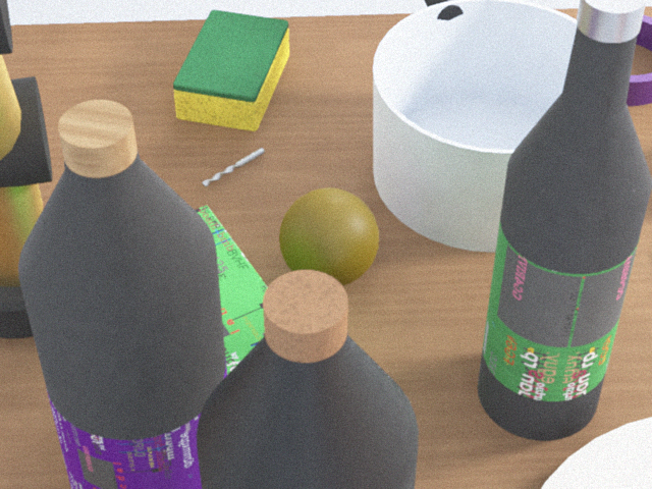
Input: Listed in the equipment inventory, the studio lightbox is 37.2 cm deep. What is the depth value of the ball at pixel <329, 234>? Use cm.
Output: About 83.4 cm
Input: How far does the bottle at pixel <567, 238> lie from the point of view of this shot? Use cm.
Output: About 66.8 cm
